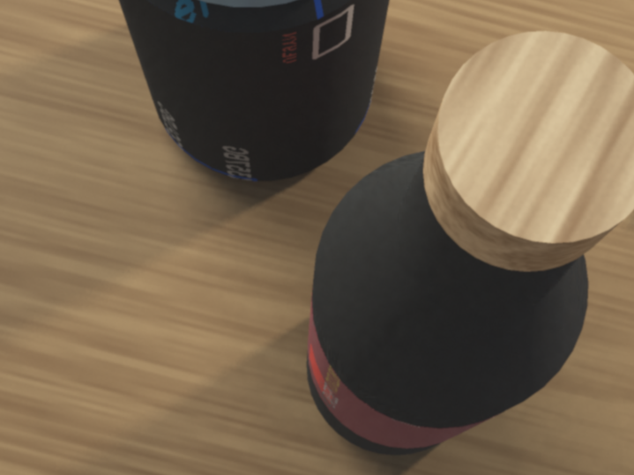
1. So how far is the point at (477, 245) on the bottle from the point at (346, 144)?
9 in
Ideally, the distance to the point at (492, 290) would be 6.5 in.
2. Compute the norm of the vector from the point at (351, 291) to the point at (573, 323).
1.8 in
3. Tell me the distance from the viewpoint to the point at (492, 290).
6.8 in
